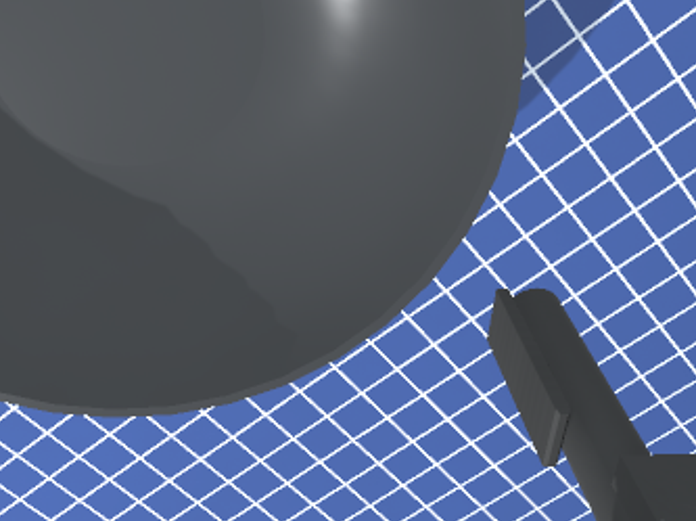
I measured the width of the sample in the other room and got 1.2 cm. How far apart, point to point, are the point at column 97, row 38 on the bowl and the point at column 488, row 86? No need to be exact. About 10 cm, straight-line.
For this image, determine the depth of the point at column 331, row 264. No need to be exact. 24 cm from the camera.
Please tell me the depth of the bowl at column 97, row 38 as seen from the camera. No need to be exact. The camera is 22 cm from the bowl at column 97, row 38.
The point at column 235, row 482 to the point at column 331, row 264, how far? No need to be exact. Looks like 11 cm.
